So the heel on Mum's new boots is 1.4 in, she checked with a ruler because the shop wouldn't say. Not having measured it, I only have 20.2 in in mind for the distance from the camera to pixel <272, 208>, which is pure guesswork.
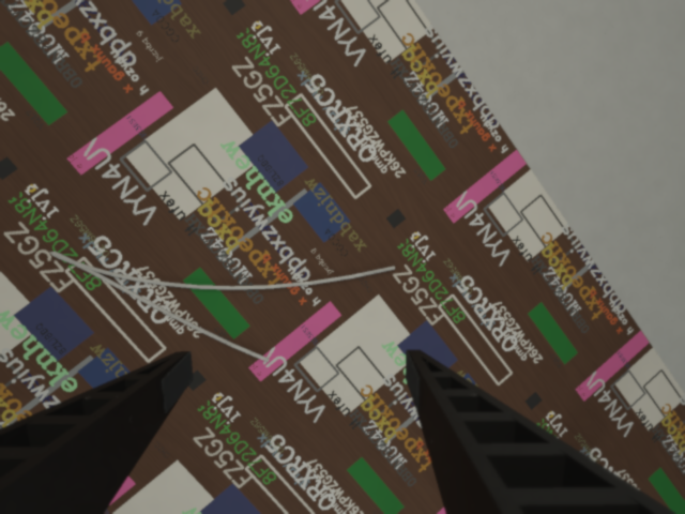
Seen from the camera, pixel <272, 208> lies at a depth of 14 in.
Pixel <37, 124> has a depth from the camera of 12.8 in.
